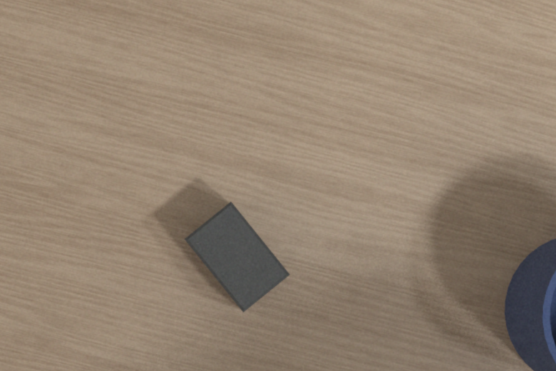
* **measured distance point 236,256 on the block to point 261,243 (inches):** 0.5
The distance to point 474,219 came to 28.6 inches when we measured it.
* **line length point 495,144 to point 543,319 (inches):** 4.7
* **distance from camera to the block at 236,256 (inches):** 27.2
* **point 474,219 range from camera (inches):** 28.6
